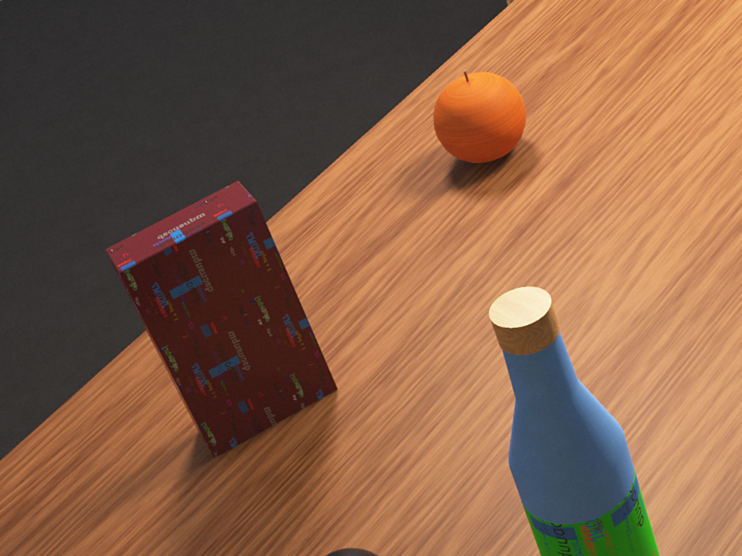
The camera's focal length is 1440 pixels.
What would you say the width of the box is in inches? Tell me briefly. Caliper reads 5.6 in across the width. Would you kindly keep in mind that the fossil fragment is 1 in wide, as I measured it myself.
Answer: 5.6 in wide.
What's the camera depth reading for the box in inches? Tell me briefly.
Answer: 53.9 in from the camera.
